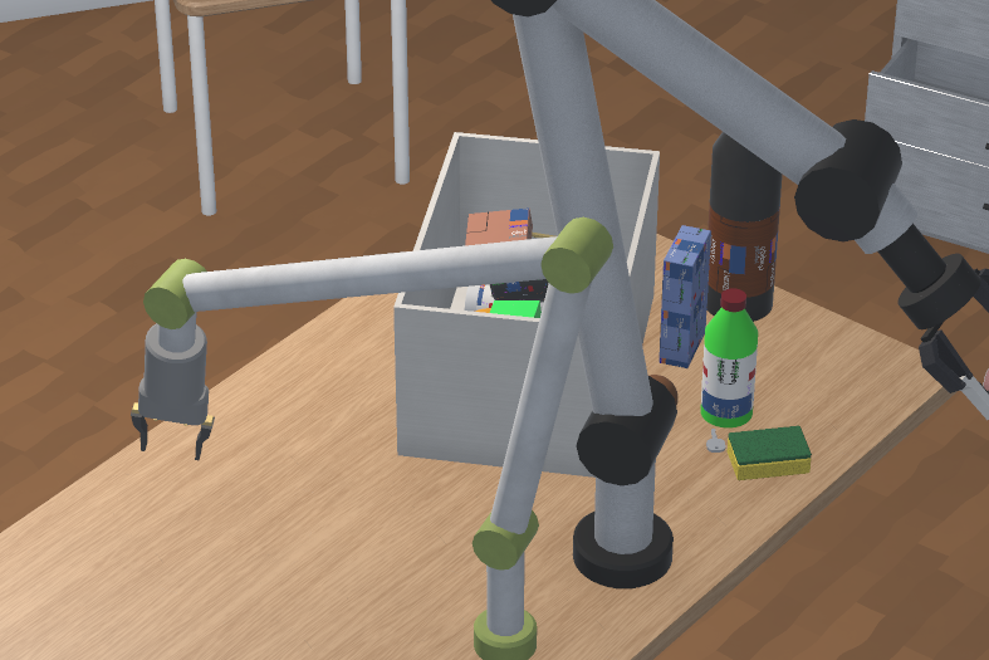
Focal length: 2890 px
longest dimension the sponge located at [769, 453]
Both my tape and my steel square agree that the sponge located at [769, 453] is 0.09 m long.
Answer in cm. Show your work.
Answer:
Actual span ~ 9.0 cm (given)
There's nothing to calculate: the length is 9.0 cm.
